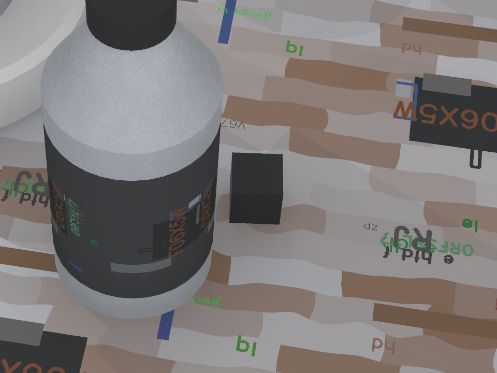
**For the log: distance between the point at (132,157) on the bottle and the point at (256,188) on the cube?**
Approx. 4.2 inches

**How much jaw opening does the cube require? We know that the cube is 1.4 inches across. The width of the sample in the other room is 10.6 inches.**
1.4 inches

